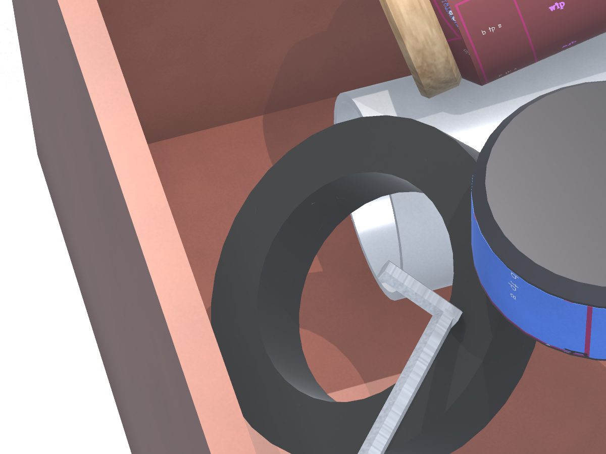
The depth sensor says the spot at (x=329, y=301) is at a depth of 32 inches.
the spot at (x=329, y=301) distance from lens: 32 inches.
